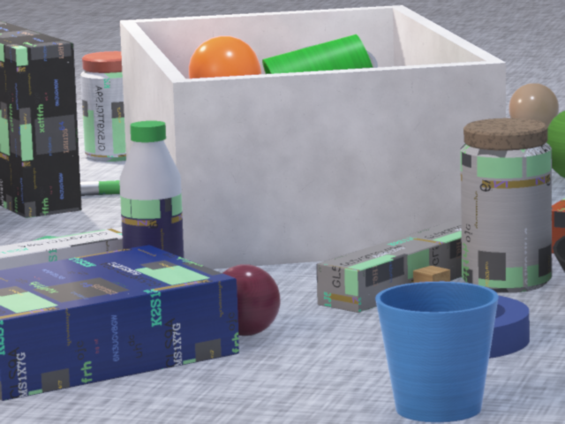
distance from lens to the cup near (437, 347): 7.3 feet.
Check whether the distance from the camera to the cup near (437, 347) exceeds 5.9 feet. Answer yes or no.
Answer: yes
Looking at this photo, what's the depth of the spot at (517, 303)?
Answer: 8.4 feet
